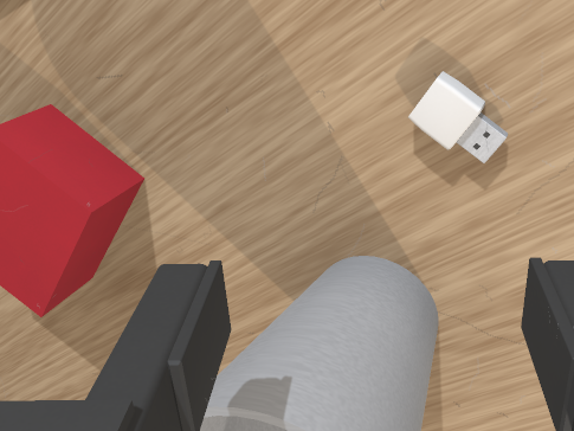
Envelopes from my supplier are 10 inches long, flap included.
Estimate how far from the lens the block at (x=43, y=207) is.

That's 10.3 inches.

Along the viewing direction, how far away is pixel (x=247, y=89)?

Maybe 9.2 inches.

